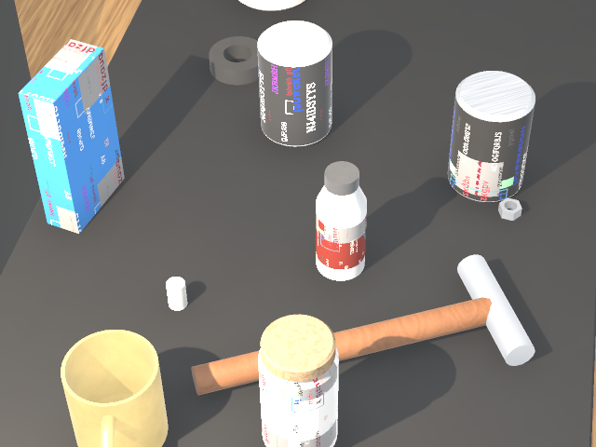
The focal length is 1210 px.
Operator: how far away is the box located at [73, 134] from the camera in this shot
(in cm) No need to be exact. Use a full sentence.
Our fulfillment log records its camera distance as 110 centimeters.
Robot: The depth of the box located at [73, 134] is 110 centimeters.
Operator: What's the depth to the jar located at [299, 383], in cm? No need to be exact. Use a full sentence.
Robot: The distance from the camera to the jar located at [299, 383] is 90 centimeters.
